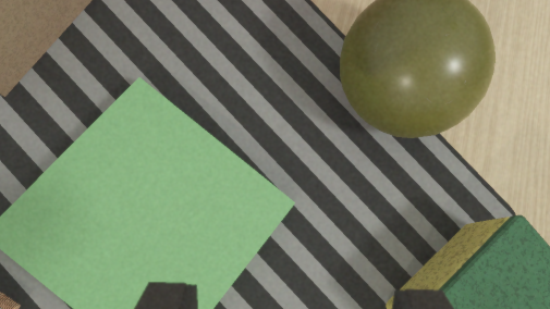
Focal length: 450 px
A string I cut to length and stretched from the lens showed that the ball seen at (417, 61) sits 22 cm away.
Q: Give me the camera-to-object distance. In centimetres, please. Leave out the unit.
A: 22
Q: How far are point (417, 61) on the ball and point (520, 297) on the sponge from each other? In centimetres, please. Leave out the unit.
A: 13
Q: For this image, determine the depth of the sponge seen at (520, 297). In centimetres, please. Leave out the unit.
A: 22.6
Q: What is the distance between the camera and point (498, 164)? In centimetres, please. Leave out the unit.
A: 30.2
